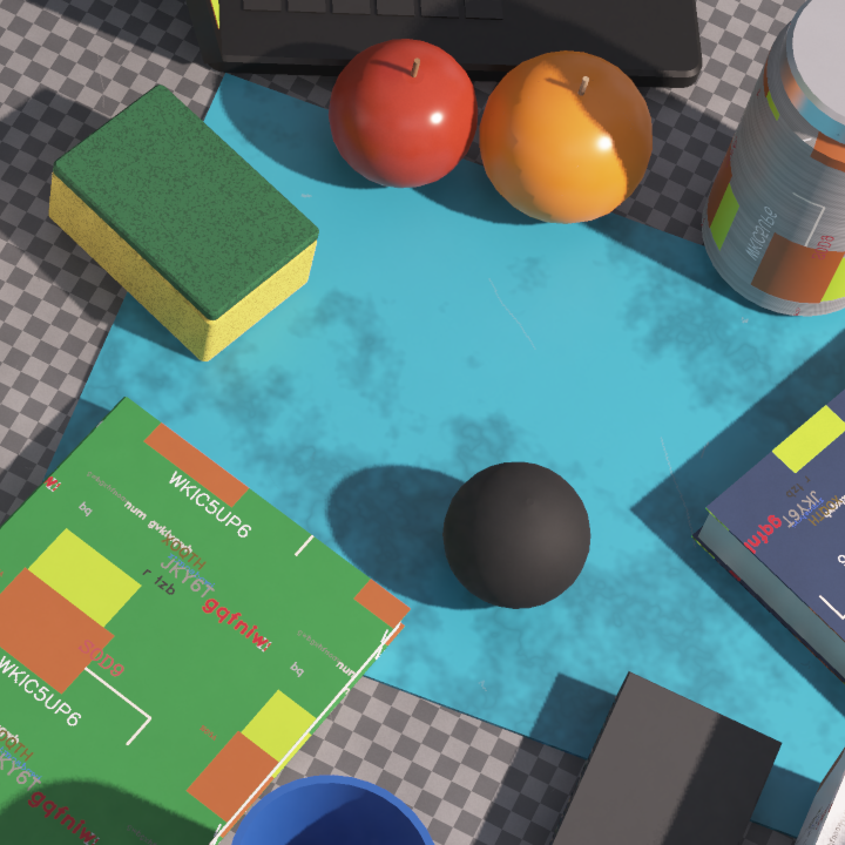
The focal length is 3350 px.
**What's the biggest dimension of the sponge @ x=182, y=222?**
10cm or so.

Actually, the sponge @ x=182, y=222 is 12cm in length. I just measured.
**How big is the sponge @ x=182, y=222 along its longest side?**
The answer is 12cm.

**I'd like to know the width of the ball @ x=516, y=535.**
7cm

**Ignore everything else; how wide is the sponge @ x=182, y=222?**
8cm wide.

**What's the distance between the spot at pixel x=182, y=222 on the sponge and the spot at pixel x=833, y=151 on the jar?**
Straight line: 30cm.

